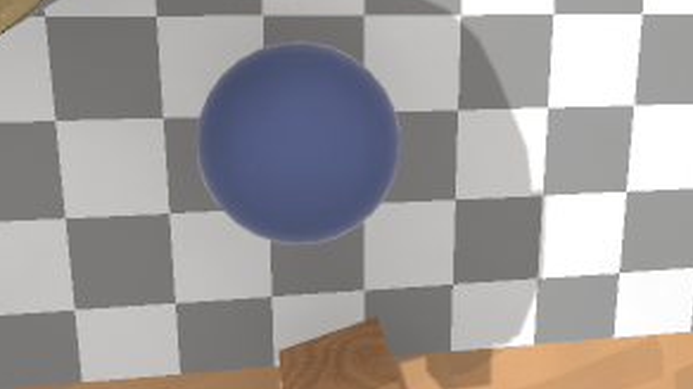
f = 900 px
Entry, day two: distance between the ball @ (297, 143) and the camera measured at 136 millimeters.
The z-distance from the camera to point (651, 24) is 172 millimeters.
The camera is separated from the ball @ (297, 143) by 136 millimeters.
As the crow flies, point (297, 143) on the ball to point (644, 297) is 95 millimeters.
